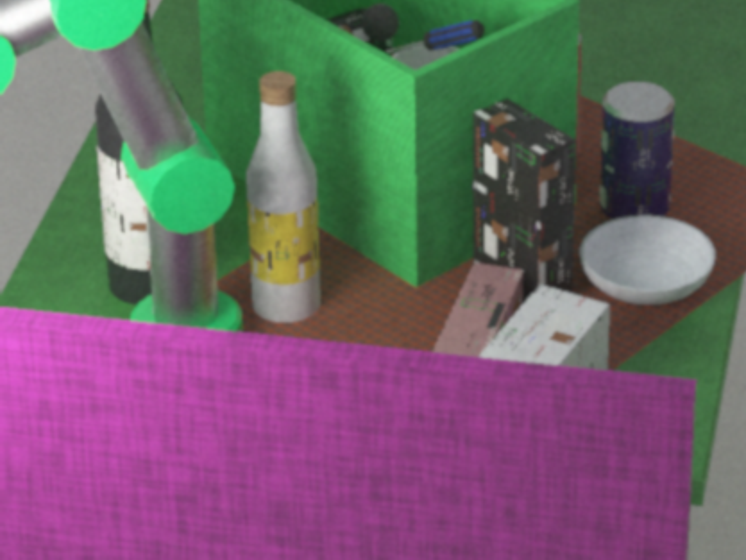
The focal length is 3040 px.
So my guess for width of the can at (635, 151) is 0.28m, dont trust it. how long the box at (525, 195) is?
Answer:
0.18m
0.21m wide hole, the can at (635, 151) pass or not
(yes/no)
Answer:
yes
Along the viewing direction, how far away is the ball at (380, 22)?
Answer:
2.83m
